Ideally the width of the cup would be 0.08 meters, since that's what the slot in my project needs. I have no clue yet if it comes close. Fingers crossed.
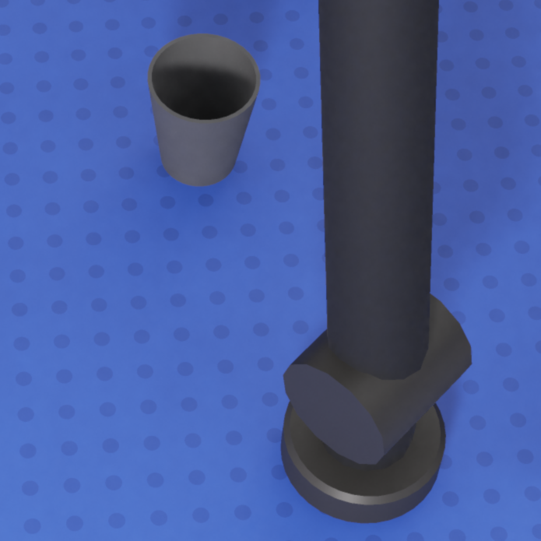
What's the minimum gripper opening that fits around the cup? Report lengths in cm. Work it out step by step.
Distance from the camera ≈ 158.1 cm
Opposite edges: (154, 117), (255, 100)
Size in pixels = √((255 - 154)² + (117 - 100)²) = 102 px
Focal length ≈ 2260 px
True size = distance from the camera · size in pixels / focal length = 158.1 · 102 / 2260 = 7.1 cm
